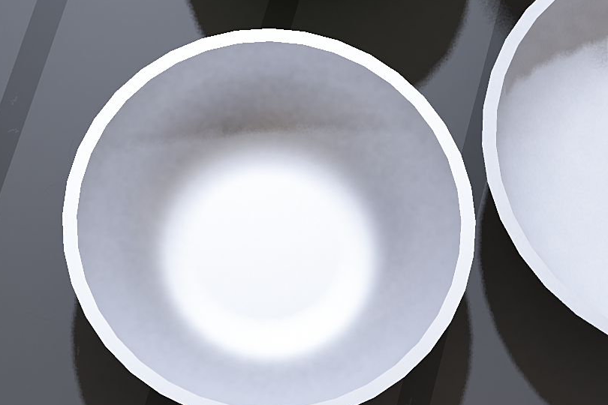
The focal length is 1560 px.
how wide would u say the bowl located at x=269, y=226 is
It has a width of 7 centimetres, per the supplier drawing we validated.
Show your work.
Real size = 7.0 cm (from the question)
So the width is 7.0 cm.
